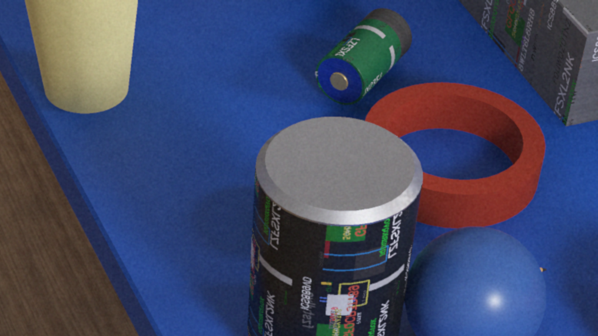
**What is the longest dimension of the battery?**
~6.8 centimeters

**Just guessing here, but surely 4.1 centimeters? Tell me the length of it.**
~6.8 centimeters

